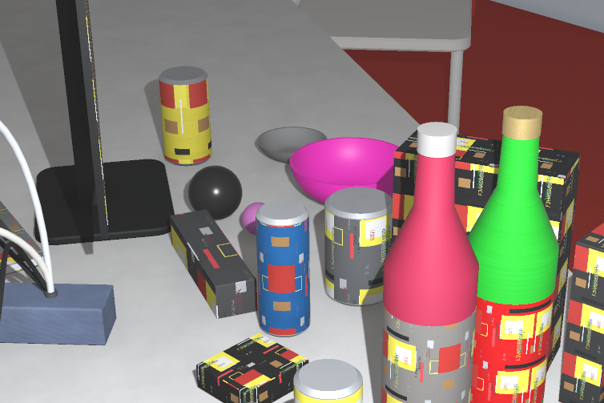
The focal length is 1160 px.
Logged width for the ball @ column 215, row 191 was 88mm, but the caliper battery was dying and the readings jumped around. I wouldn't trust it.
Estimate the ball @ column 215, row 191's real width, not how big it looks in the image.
65mm
